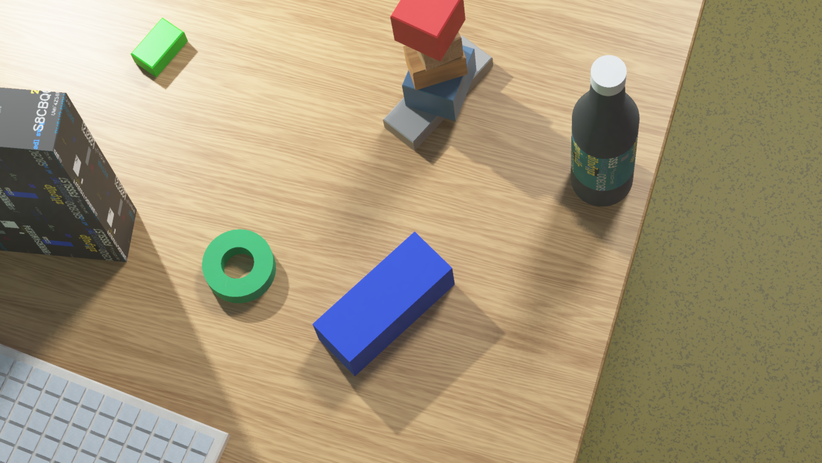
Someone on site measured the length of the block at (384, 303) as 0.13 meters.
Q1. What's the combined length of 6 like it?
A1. 0.78 meters

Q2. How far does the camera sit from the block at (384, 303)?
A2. ~1.55 meters

